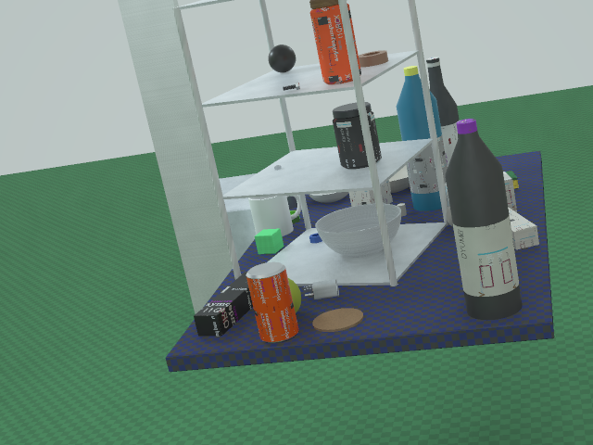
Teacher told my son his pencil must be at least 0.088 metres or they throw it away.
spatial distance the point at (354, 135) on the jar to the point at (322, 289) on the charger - 0.3 metres
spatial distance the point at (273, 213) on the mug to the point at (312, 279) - 0.34 metres
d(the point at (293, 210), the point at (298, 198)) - 0.07 metres
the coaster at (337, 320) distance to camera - 1.64 metres
